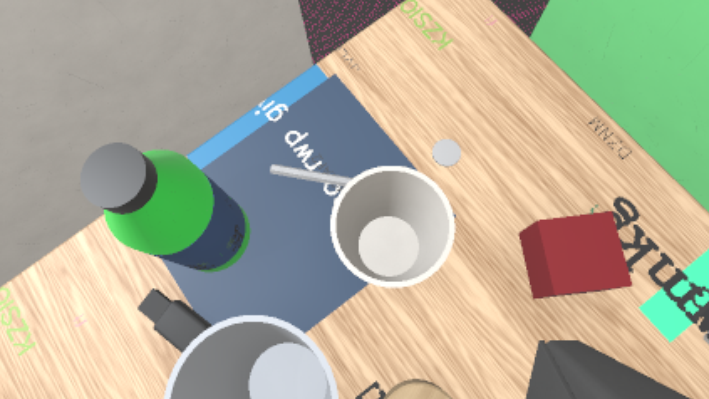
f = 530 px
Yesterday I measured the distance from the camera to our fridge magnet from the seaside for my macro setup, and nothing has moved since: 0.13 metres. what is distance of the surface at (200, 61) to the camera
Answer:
~0.87 metres
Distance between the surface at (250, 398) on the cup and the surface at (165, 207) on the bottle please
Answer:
~0.156 metres
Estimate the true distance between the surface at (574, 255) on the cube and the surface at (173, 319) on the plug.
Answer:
~0.25 metres
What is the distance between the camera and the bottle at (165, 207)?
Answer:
~0.249 metres
